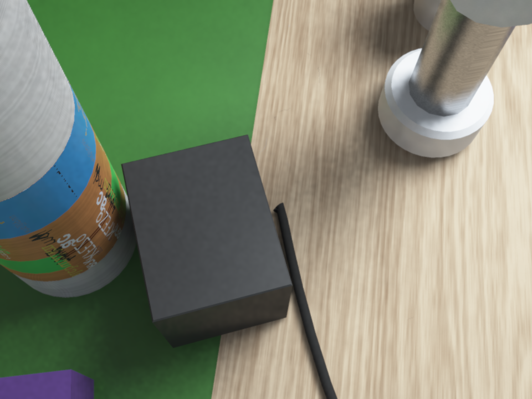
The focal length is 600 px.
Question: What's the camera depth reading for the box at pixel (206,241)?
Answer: The depth is 32.9 centimeters.

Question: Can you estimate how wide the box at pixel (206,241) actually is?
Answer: Approximately 7.5 centimeters.

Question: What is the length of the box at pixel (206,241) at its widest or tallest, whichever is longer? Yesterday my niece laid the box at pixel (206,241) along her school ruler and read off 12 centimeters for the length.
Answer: 12 centimeters.

